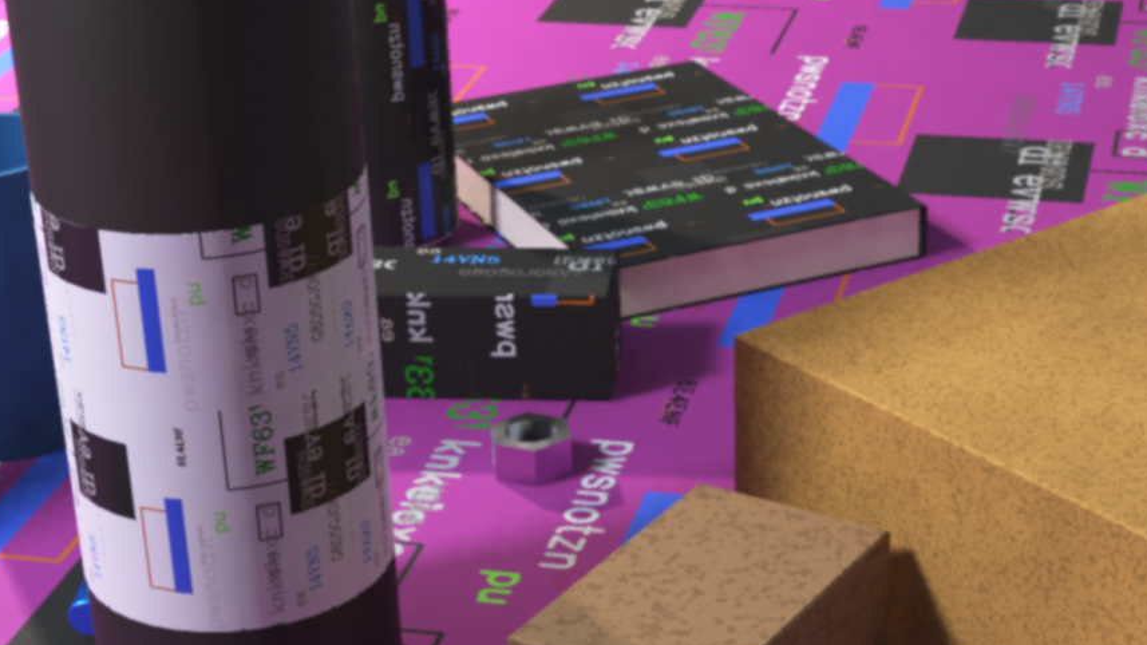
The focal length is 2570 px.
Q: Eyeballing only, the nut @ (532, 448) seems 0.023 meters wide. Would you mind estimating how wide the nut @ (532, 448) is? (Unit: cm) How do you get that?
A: Distance from the camera ≈ 85.0 cm
Endpoints: (493, 451), (570, 447)
Span in pixels = sqrt((570 - 493)^2 + (451 - 447)^2) = 77 px
Actual span = distance from the camera * span in pixels / focal length = 85.0 * 77 / 2570 = 2.5 cm
